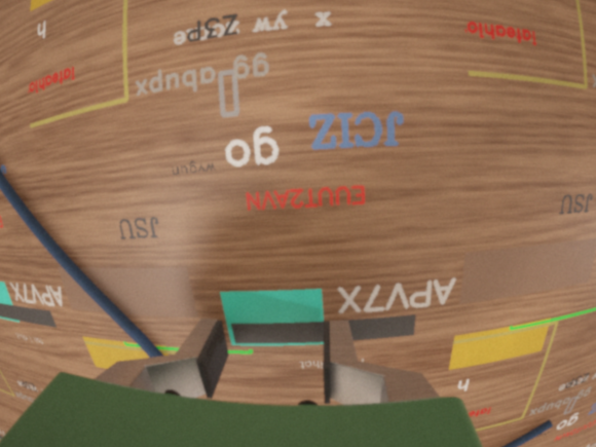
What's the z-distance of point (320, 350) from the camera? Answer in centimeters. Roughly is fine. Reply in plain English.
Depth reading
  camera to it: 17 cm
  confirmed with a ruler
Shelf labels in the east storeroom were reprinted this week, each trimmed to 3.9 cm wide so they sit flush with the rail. According to the information above, 17 cm.
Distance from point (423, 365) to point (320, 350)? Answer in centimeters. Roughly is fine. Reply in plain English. It comes to 6 cm.
